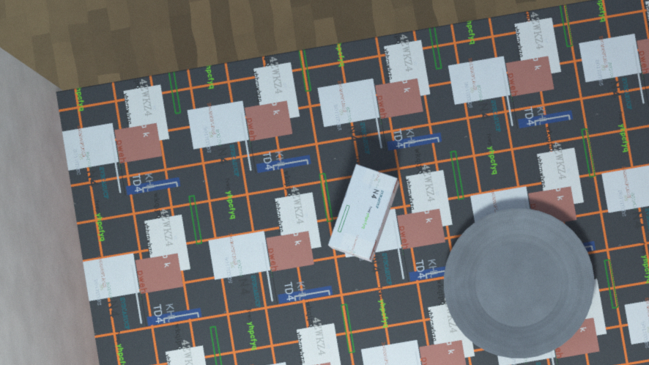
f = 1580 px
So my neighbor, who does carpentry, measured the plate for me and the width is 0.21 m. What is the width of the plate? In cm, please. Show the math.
Physical size ≈ 21.0 cm (given)
There's nothing to calculate: the width is 21.0 cm.
